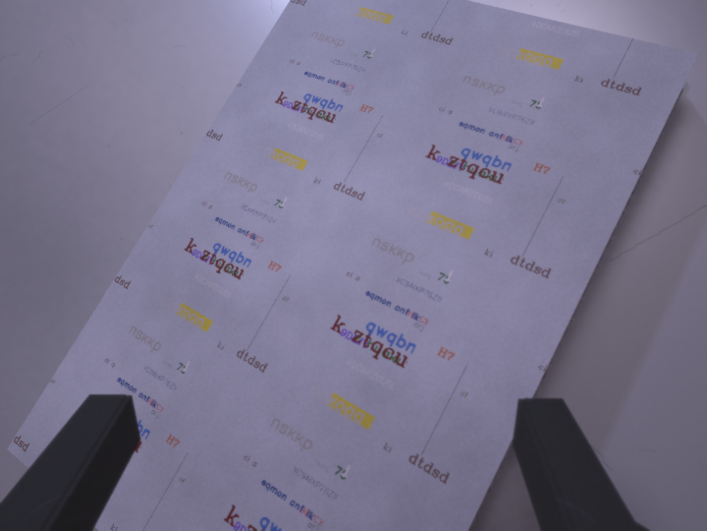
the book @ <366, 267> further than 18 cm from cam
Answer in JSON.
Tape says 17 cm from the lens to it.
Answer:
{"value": false}
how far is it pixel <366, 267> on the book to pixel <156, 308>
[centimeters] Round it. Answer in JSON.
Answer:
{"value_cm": 7}
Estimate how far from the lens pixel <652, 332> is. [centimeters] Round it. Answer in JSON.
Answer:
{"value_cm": 15}
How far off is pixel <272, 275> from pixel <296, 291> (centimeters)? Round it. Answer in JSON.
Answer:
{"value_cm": 1}
